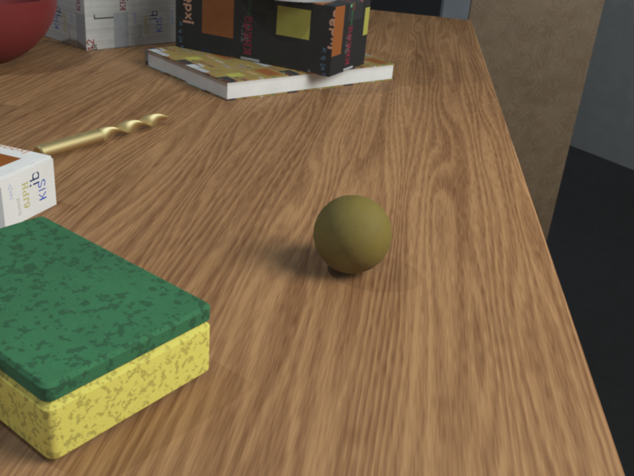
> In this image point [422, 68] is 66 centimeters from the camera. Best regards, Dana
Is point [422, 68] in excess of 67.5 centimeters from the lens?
Nope.
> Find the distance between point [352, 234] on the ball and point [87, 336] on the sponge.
11.2 centimeters.
